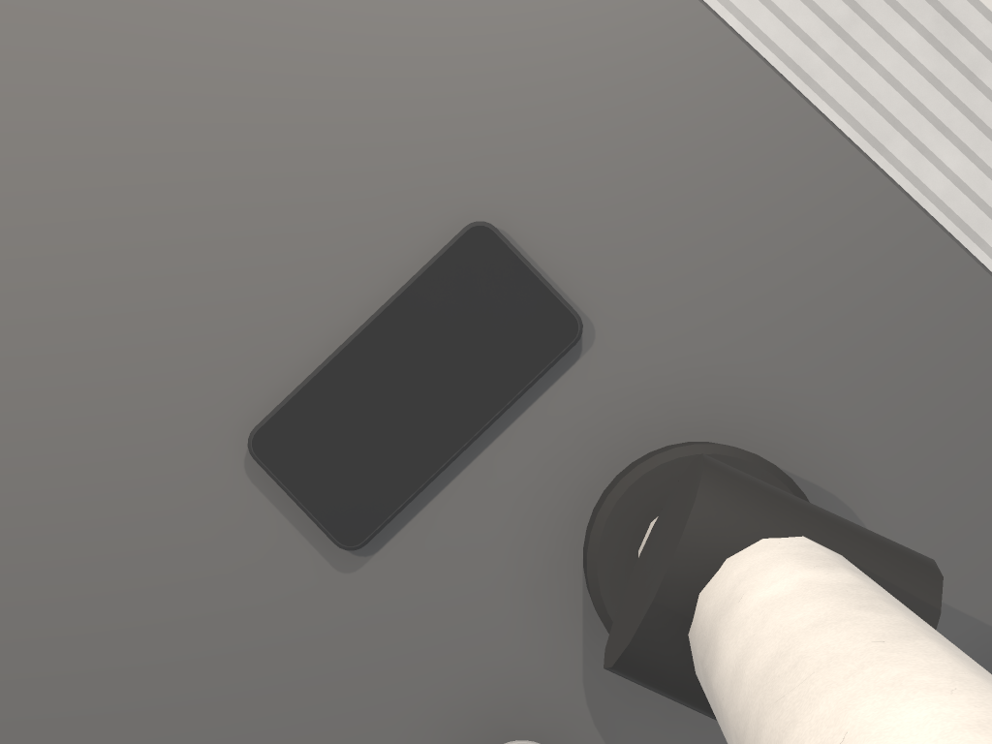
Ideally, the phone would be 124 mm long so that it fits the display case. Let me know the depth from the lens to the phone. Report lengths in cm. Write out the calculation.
Physical size ≈ 14.2 cm
Edges: (294, 501), (536, 270)
Size in the image = √((536 - 294)² + (501 - 270)²) = 335 px
Focal length ≈ 1640 px
Depth = focal length · physical size / size in the image = 1640 · 14.2 / 335 = 69.5 cm
